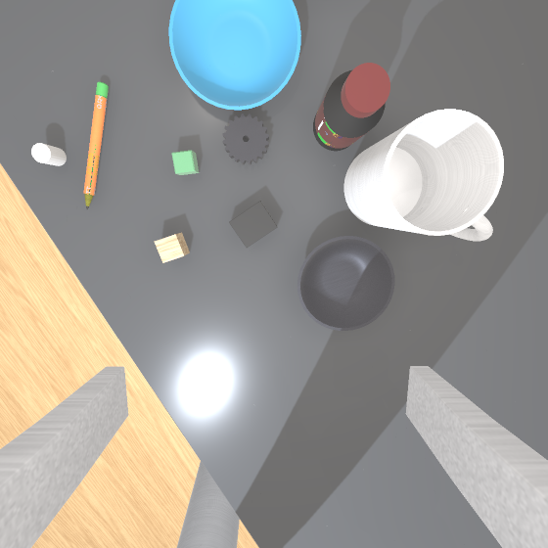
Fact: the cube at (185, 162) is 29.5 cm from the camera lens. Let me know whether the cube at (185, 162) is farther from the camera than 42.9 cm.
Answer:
no
